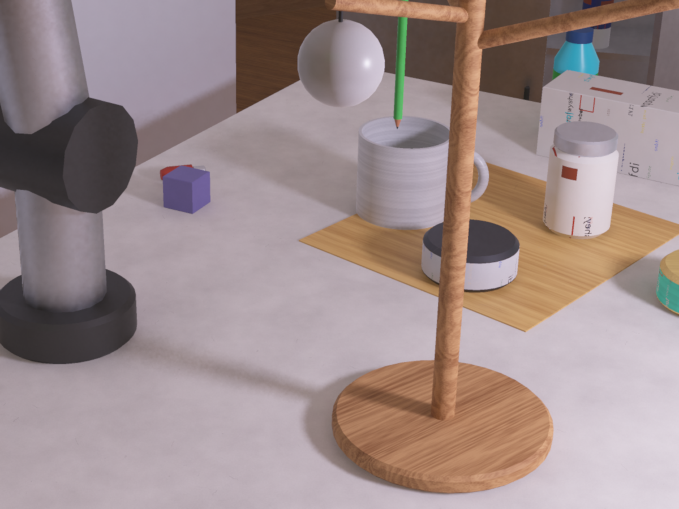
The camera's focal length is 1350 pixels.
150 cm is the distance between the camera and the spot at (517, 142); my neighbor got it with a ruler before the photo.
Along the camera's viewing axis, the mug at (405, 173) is 125.7 cm out.
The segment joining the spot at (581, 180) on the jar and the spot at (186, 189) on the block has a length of 37.2 cm.
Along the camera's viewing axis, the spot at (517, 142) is 150 cm out.
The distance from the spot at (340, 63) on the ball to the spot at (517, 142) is 76.6 cm.
